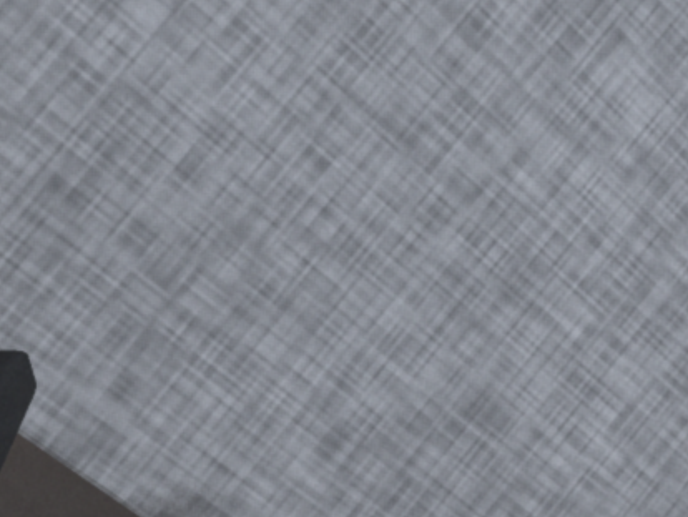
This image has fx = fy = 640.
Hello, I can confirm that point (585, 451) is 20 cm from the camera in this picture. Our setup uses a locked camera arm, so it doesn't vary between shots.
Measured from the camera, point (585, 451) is 20 cm away.
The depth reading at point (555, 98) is 18.1 cm.
